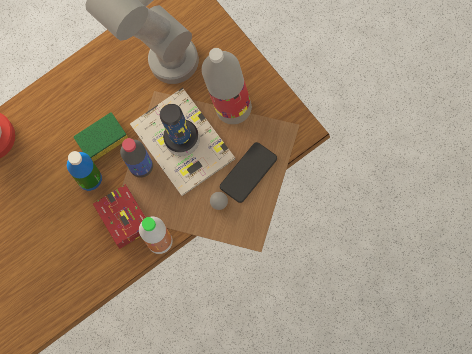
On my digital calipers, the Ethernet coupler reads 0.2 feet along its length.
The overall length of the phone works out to 0.5 feet.
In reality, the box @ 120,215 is 0.3 feet wide.
